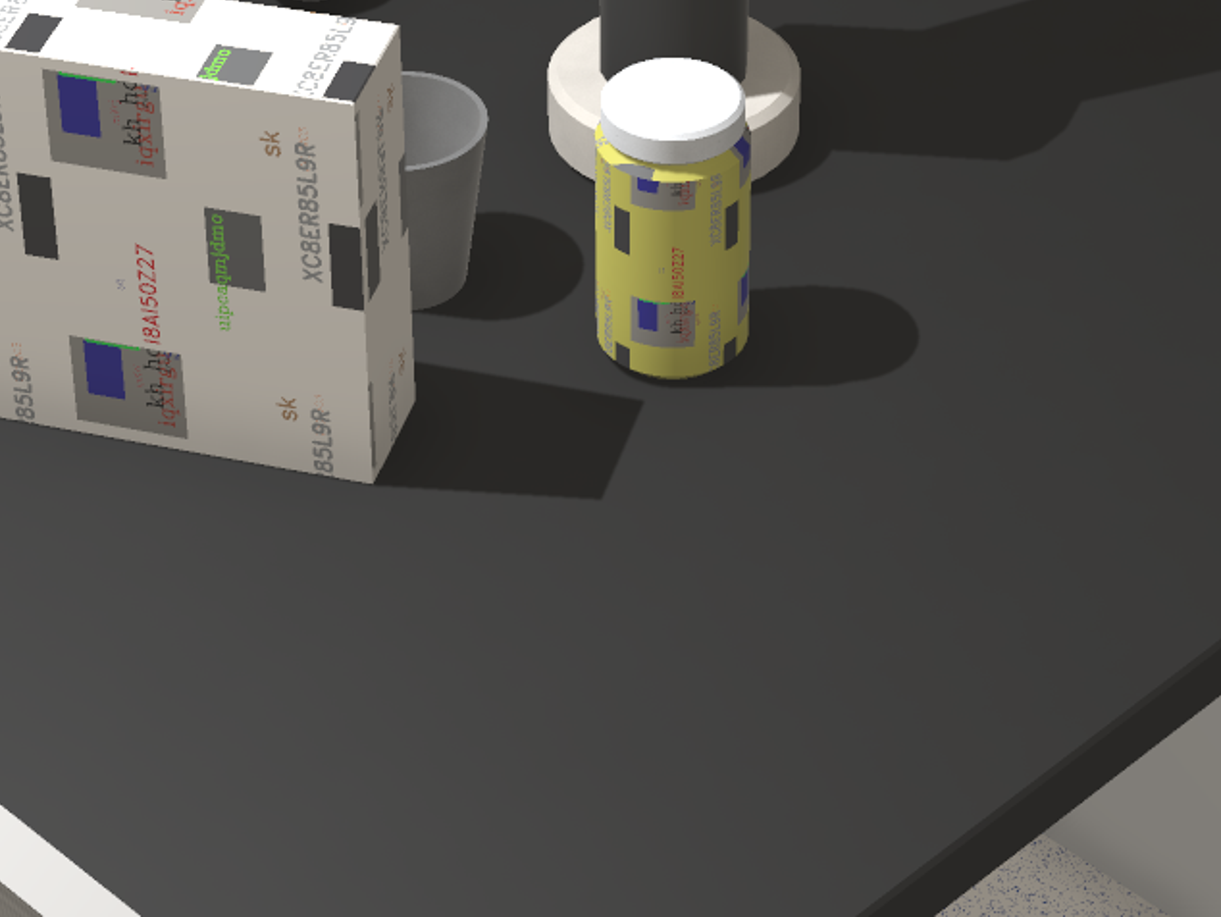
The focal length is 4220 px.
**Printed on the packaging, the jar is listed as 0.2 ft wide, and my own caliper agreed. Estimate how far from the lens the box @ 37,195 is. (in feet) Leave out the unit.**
5.3

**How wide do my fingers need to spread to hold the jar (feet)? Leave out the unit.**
0.2

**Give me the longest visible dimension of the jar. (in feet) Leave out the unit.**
0.4

